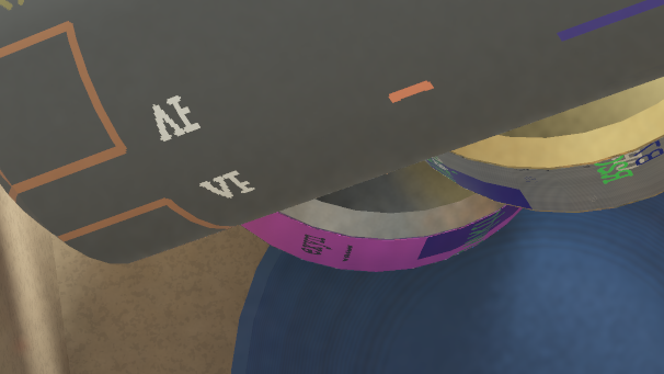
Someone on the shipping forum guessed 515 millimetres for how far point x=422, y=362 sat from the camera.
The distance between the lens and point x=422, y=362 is 442 millimetres.
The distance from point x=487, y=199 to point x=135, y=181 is 95 millimetres.
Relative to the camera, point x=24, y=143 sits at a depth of 325 millimetres.
